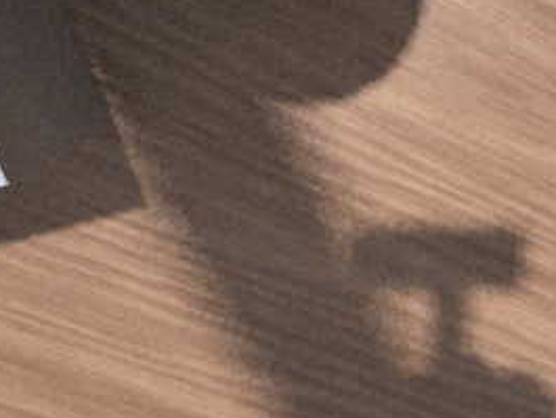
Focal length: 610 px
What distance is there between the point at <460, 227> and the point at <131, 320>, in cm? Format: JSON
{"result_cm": 13.4}

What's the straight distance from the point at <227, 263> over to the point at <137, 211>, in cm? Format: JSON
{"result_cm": 3.8}

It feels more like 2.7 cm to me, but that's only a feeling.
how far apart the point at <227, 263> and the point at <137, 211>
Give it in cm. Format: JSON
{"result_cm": 3.8}

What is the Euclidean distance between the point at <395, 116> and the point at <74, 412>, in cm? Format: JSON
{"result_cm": 17.9}

